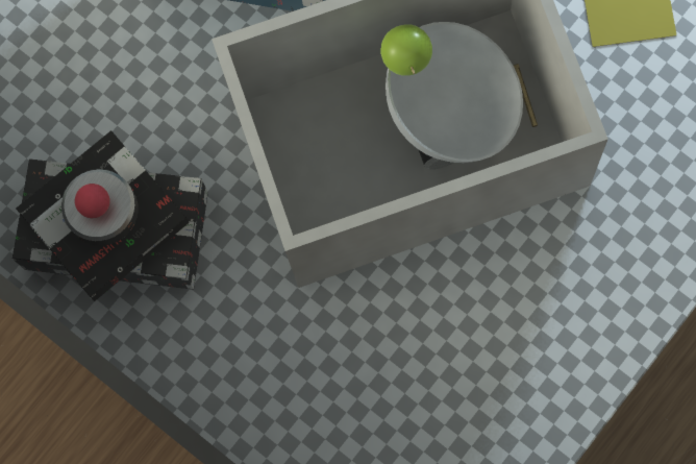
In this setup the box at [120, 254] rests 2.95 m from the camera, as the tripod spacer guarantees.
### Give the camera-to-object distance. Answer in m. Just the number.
2.95

